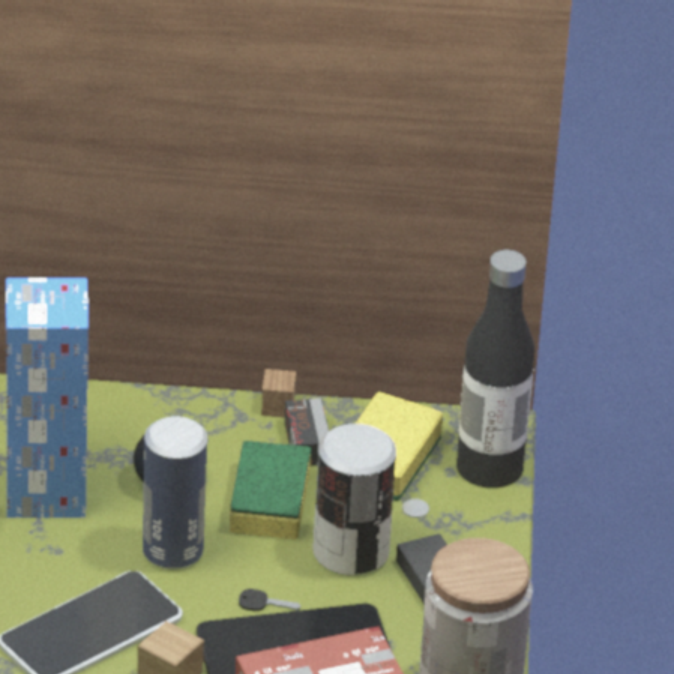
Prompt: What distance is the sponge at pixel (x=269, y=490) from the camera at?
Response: 392 cm

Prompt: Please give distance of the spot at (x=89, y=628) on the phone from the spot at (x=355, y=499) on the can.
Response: 25 cm

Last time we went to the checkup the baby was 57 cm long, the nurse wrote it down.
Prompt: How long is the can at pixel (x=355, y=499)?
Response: 13 cm

